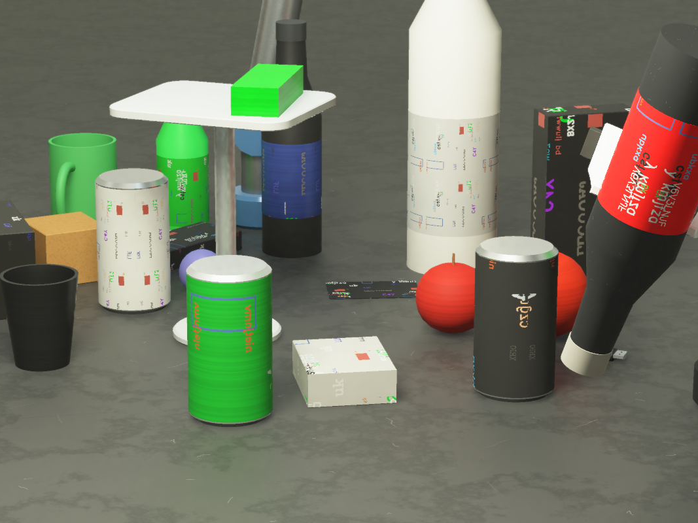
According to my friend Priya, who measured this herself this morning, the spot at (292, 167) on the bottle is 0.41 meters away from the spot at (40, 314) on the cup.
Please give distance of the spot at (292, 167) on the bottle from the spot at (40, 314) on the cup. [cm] 41 cm
